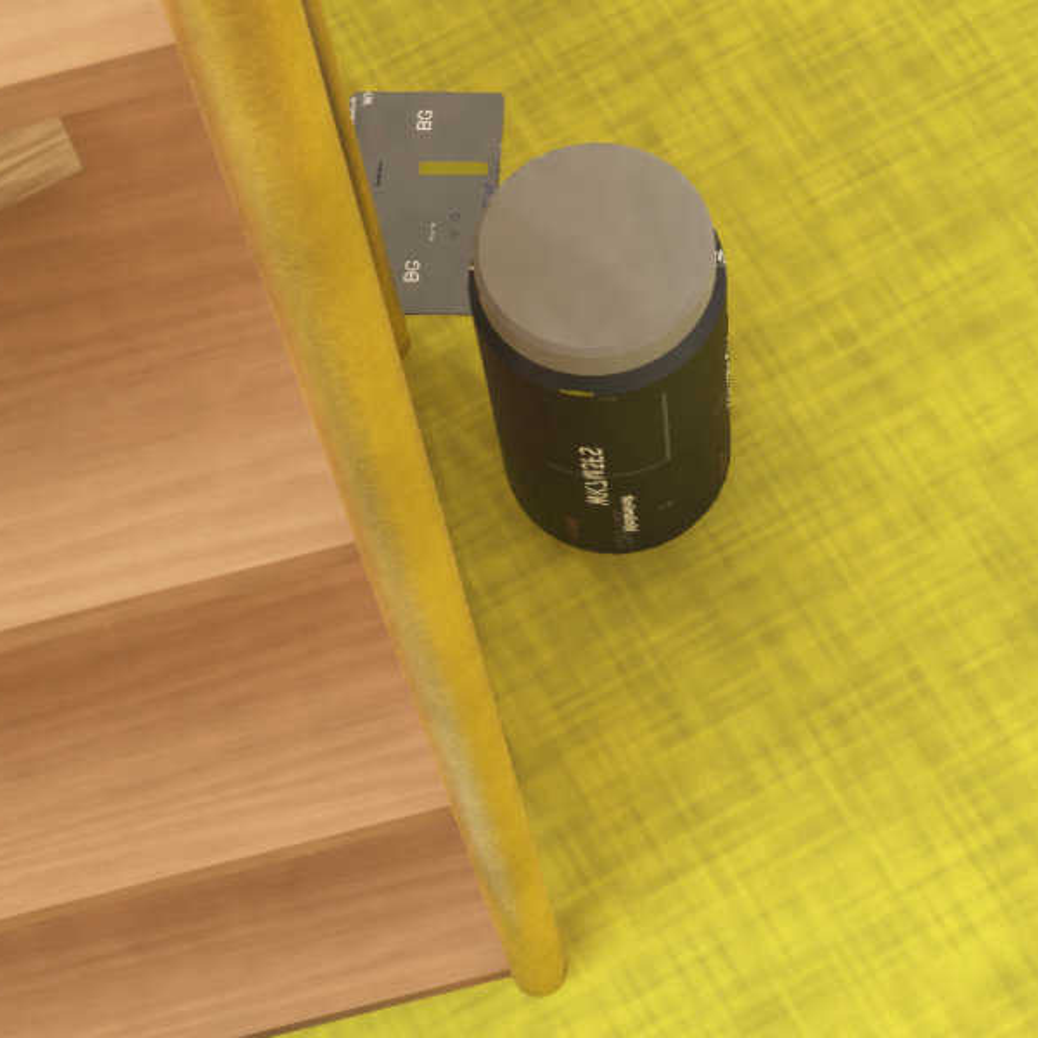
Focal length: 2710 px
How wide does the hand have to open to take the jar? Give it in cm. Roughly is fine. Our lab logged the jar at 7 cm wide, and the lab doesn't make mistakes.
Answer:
The width across the jar works out to 7 cm.
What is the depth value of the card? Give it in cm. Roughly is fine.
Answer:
The range from the camera to the card is 91 cm.
